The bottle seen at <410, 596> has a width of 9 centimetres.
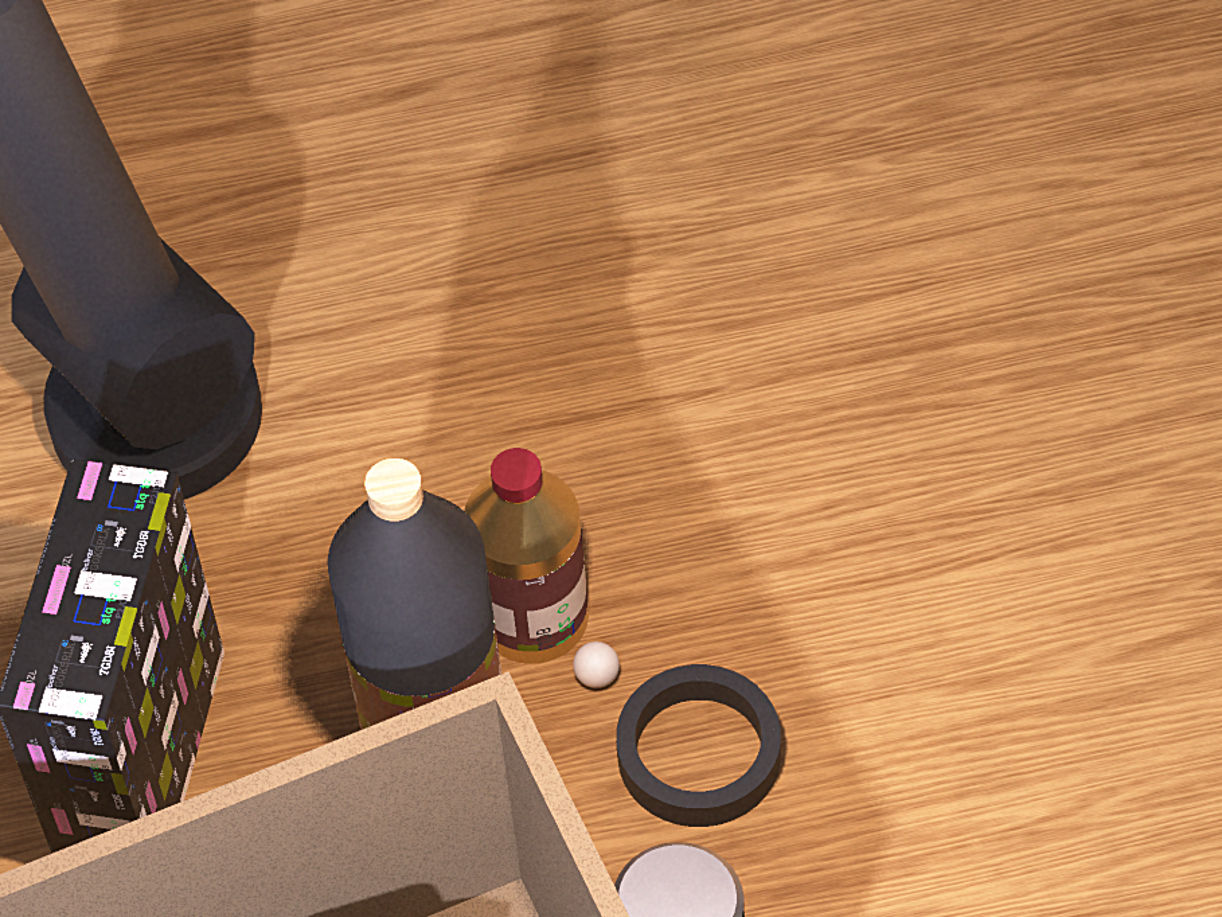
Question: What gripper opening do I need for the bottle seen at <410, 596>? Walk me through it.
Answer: Physical span ≈ 9.0 cm, as given
Answer: 9.0 cm
